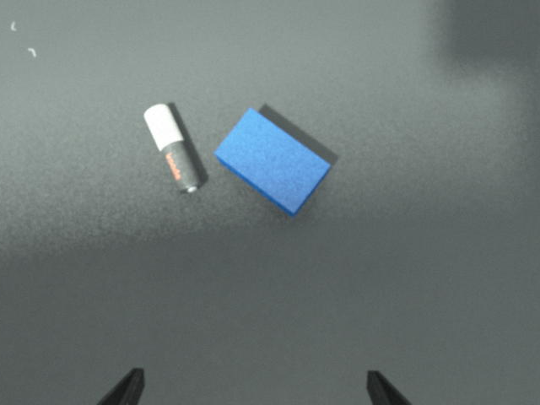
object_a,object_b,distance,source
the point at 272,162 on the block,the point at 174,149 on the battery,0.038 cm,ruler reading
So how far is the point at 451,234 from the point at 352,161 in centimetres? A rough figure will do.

approx 7 cm

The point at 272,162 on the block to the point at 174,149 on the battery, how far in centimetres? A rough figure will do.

0.038 cm can't be right. It looks like about 5 cm.

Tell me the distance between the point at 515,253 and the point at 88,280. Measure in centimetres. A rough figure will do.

Estimated: 23 cm.

